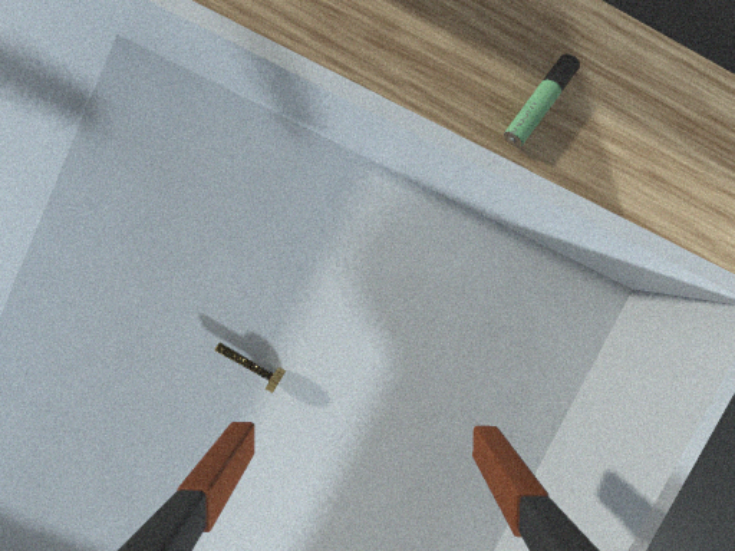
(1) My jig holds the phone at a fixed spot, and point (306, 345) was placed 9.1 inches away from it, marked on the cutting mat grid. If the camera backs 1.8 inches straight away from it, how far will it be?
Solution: That comes to 10.9 inches.
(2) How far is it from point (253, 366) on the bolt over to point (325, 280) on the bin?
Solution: I get 2.7 inches.
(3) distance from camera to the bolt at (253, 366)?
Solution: The depth is 8.7 inches.
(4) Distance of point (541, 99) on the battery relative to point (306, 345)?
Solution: Straight line: 8.2 inches.
